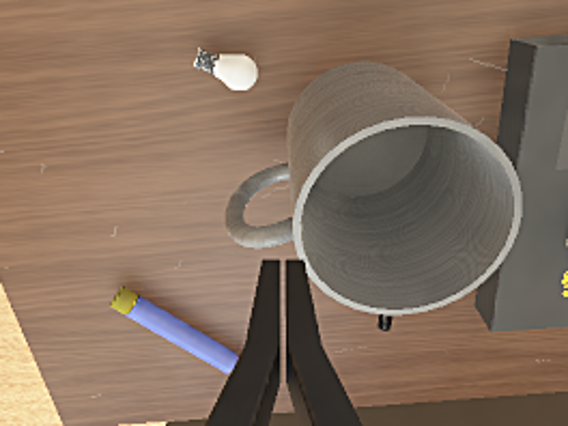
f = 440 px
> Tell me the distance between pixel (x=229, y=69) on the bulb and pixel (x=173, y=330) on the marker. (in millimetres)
Approximately 197 millimeters.
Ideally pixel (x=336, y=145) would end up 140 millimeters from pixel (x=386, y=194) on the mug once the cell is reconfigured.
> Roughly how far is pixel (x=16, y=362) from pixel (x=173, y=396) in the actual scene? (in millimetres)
Approximately 1239 millimeters.
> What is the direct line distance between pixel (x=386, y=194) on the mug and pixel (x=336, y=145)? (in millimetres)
Approximately 132 millimeters.
